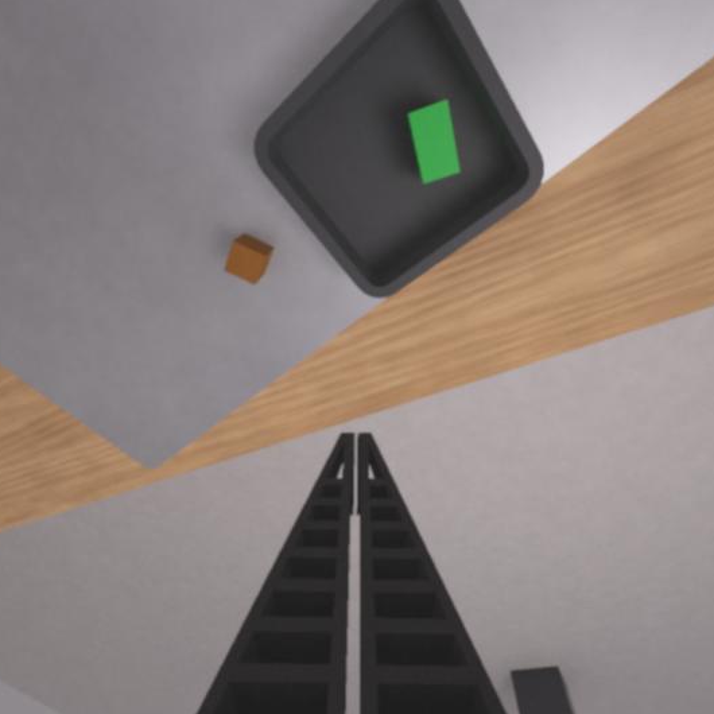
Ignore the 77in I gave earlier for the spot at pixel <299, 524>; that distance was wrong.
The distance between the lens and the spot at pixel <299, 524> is 4in.
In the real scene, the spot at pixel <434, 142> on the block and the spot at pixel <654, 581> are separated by 99in, point to point.
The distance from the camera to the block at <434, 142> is 8in.
